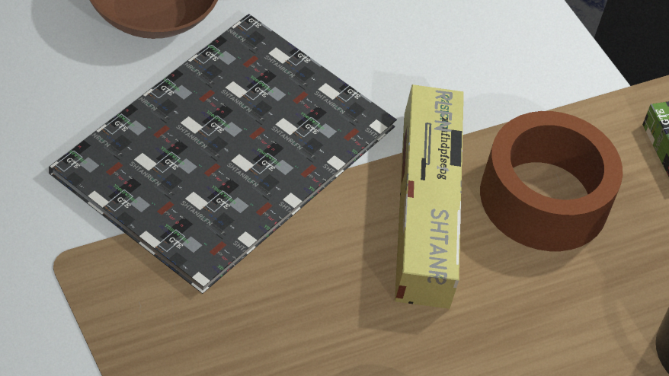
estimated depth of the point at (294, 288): 1.53 meters.
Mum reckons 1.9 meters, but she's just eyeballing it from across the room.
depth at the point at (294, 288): 1.53 meters.
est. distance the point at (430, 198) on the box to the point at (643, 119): 0.24 meters.
